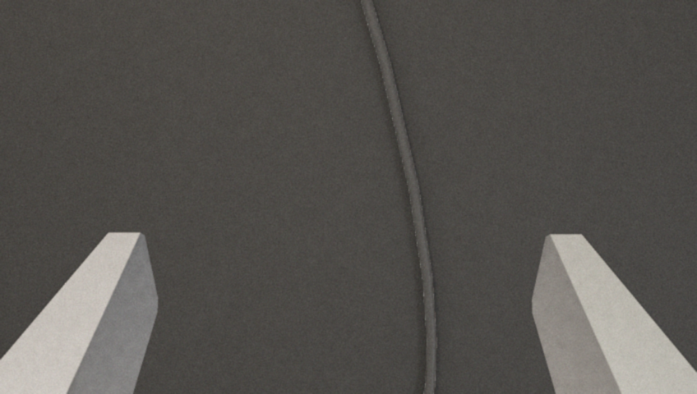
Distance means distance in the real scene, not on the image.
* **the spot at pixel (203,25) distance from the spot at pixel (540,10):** 13.8 cm.
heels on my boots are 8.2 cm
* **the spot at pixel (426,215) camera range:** 29.2 cm.
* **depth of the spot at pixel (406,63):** 27.9 cm.
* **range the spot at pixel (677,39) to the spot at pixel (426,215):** 12.5 cm.
